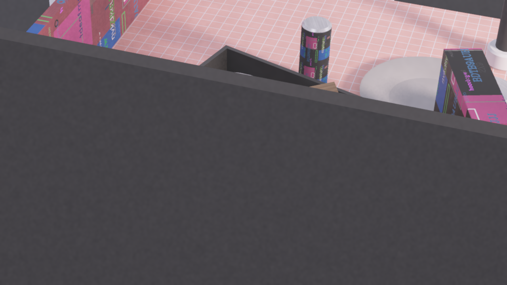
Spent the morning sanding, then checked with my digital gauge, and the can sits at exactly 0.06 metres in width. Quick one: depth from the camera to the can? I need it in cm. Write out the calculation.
Physical size = 6.0 cm, as given
Opposite edges: (300, 47), (329, 50)
Size in pixels = sqrt((329 - 300)**2 + (50 - 47)**2) = 29 px
Focal length ~ 1060 px
Depth = focal length * physical size / size in pixels = 1060 * 6.0 / 29 = 219.3 cm
